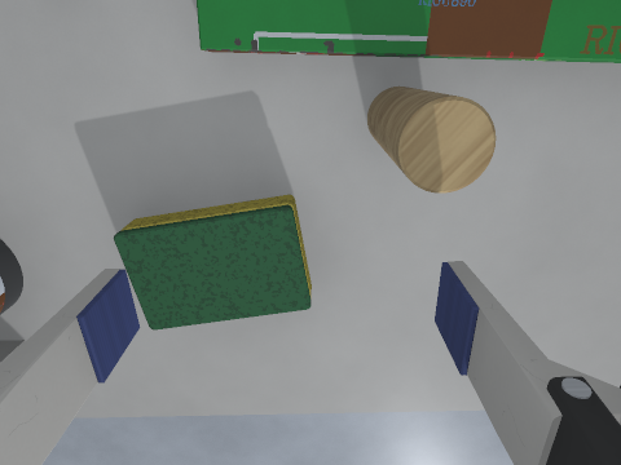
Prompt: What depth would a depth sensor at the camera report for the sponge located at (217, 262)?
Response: ~19.9 centimeters

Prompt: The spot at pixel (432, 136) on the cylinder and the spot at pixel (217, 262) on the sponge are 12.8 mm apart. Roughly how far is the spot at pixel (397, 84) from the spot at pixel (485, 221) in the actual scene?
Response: ~9.1 centimeters

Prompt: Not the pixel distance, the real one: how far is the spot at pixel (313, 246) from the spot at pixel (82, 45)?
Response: ~15.2 centimeters

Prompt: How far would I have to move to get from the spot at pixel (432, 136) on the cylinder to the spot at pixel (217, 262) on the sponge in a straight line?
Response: That 12.8 mm doesn't fit this picture. I'd estimate 12.8 centimeters.

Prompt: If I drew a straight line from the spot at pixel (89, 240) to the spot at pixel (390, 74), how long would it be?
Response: ~18.9 centimeters

